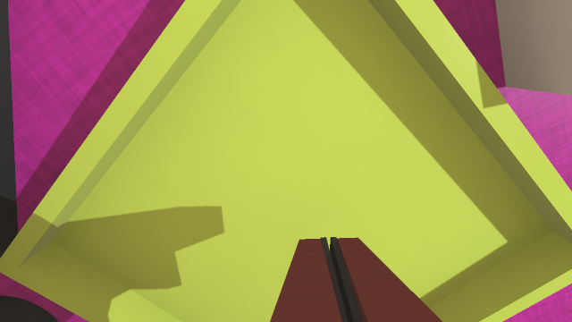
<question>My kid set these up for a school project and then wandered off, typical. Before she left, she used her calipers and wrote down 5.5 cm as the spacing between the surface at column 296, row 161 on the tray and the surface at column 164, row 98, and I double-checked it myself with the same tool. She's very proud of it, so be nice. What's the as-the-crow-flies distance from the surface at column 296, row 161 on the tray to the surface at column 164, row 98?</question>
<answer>5.5 cm</answer>
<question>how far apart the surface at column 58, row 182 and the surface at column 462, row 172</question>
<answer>~15.2 cm</answer>
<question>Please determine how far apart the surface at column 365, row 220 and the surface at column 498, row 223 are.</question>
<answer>~5.8 cm</answer>
